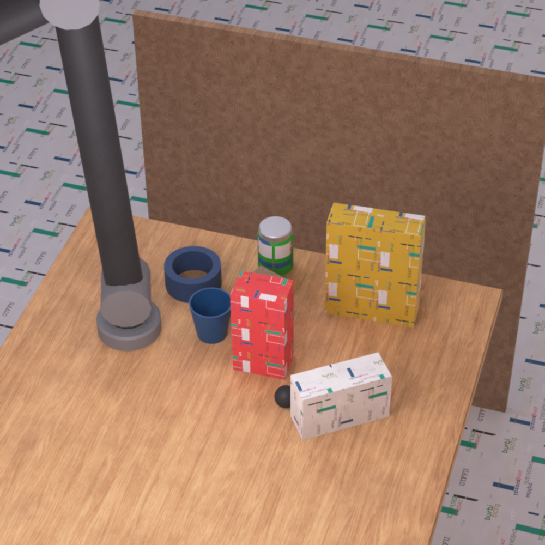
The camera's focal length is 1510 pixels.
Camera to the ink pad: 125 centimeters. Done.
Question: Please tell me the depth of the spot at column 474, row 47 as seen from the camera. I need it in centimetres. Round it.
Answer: The depth is 457 centimeters.

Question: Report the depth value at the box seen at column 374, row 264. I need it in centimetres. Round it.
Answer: Looks like 265 centimeters.

